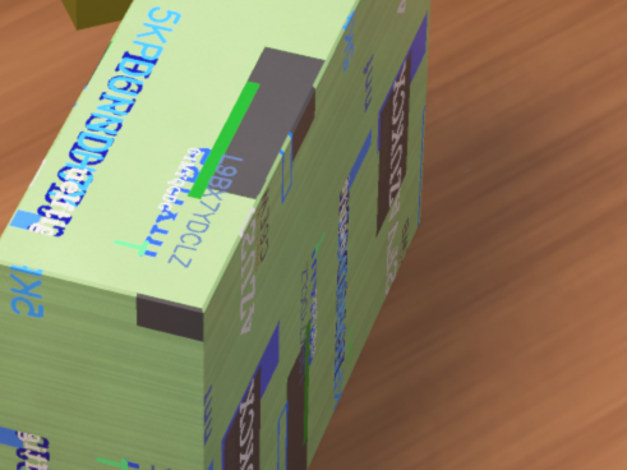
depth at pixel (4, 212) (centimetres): 127.4
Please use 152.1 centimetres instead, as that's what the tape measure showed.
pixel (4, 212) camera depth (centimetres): 152.1
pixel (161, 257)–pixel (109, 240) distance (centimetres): 1.7
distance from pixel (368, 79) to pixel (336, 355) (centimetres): 10.7
